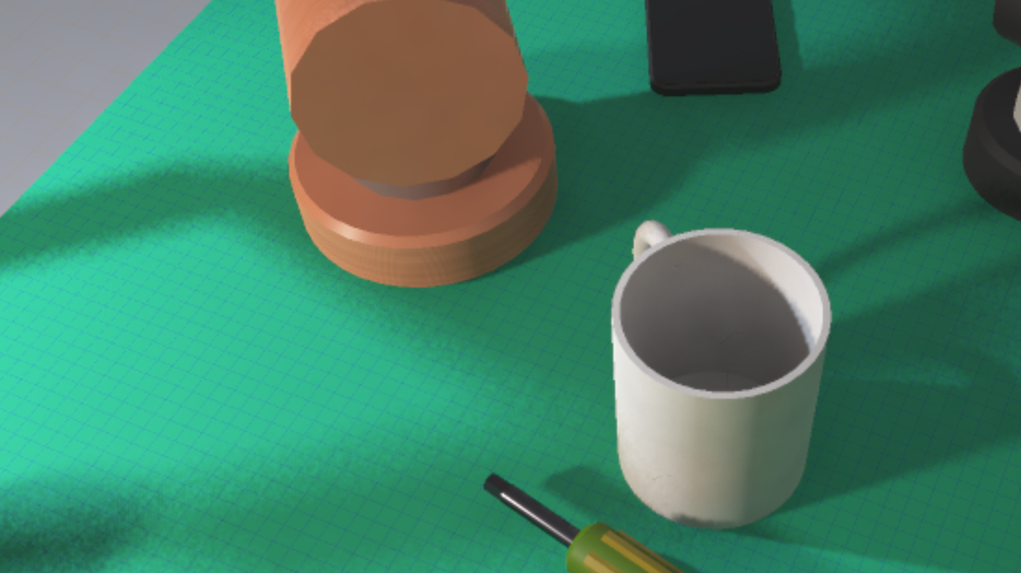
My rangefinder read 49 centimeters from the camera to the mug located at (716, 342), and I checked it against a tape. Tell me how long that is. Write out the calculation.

Distance from the camera = 49.0 cm (from the question)
Edges: (683, 523), (735, 231)
Size in the image = √((735 - 683)² + (523 - 231)²) = 297 px
Focal length ≈ 1270 px
Physical size = distance from the camera × size in the image / focal length = 49.0 × 297 / 1270 = 11.5 cm
